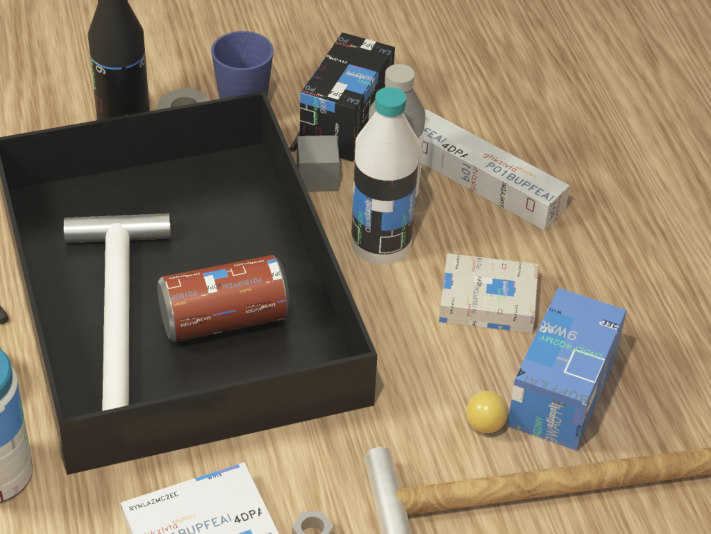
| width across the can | 0.07 m |
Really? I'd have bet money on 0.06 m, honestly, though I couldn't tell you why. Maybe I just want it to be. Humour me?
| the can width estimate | 0.07 m |
